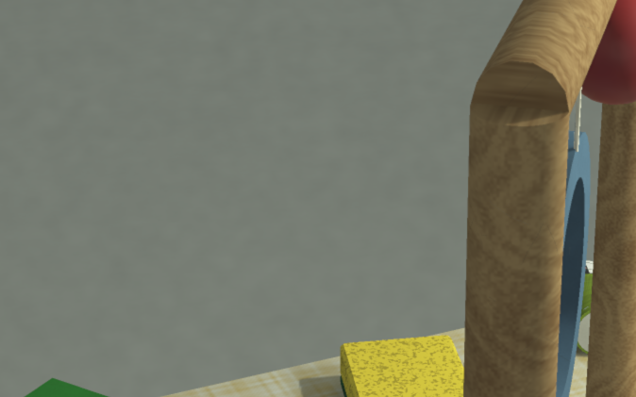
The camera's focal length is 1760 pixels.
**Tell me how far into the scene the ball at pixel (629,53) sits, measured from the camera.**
~25.4 inches

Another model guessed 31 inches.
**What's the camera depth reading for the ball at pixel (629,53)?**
~25.4 inches

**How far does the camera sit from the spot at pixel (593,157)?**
~144.8 inches

